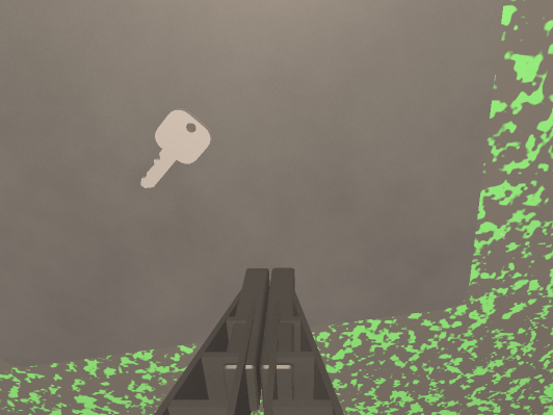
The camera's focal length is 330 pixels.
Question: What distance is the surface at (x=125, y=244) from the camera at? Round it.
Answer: 17 cm

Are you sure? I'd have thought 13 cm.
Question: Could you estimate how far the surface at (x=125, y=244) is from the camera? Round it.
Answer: 17 cm

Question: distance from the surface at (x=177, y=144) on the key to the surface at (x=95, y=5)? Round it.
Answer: 5 cm

